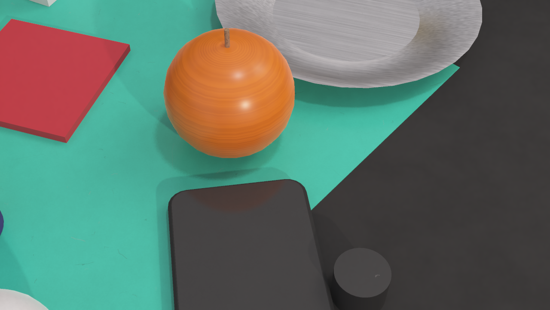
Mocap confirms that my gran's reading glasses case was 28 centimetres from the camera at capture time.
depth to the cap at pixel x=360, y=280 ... 29.9 centimetres.
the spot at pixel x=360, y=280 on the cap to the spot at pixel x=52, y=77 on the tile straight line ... 21.9 centimetres.
